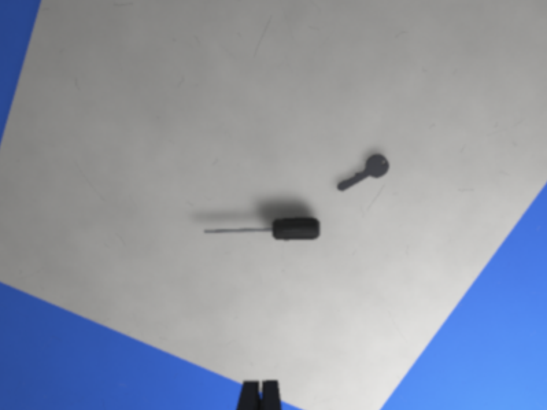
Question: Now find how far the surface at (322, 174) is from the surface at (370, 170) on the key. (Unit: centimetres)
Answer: That's roughly 4 centimetres.

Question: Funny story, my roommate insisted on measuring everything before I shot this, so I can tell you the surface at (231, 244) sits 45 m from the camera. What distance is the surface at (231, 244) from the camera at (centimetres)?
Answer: That 45 m doesn't fit this picture. I'd estimate 45 centimetres.

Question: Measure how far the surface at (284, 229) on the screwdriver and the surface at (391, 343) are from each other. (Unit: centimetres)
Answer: ~17 centimetres

